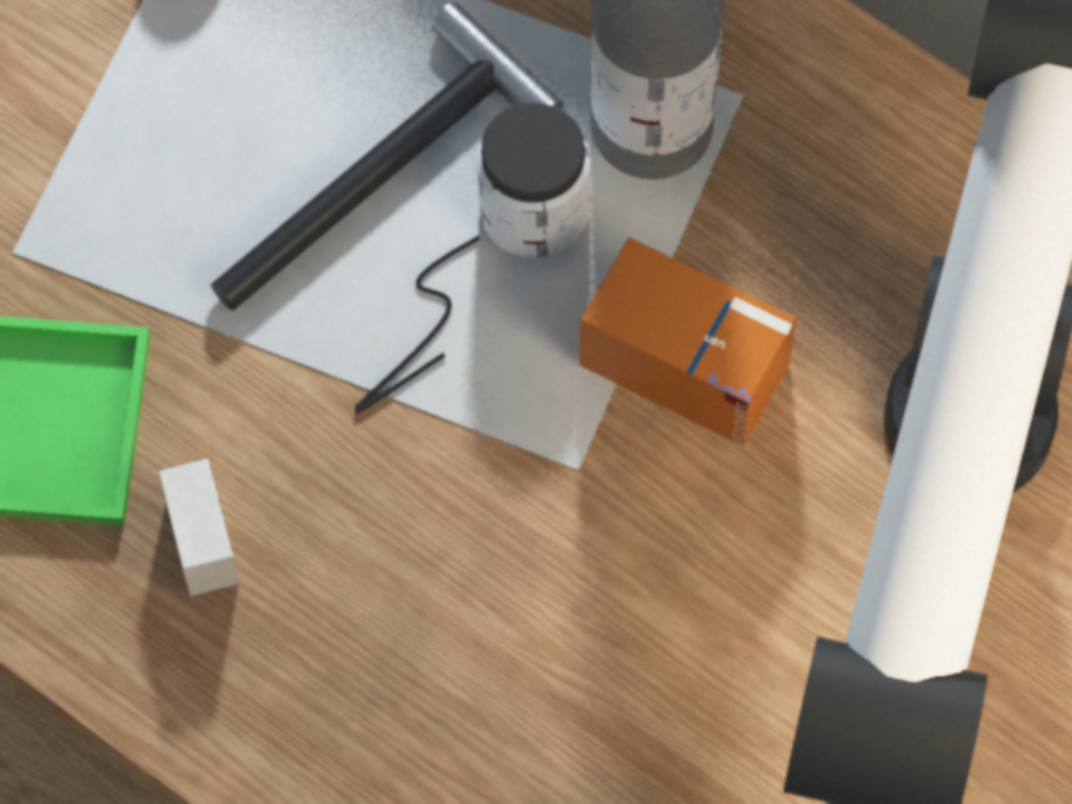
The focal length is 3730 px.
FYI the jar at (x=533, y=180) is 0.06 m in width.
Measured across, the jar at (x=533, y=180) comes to 0.06 m.
